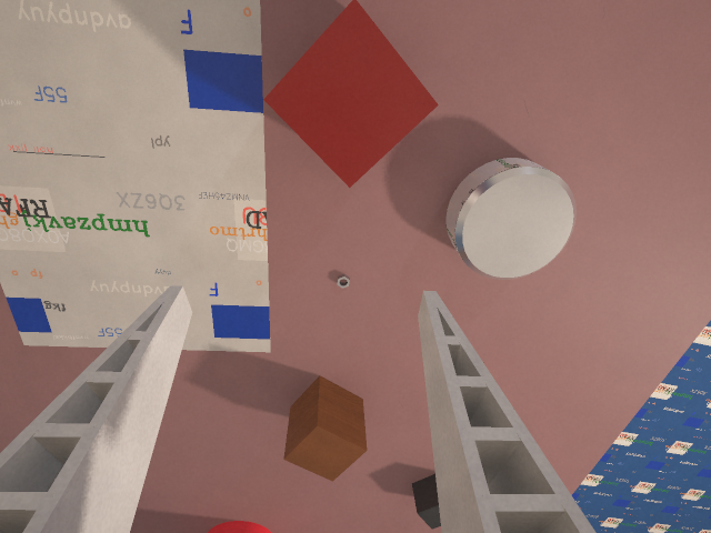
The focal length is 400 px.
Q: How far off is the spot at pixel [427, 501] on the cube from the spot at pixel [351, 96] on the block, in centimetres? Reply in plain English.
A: Somewhere around 41.3 cm.
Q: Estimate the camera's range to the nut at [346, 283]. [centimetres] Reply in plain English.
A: Estimated at 33.1 cm.
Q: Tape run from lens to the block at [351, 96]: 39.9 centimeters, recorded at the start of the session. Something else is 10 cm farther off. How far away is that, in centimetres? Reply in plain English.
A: It works out to 49.9 cm.
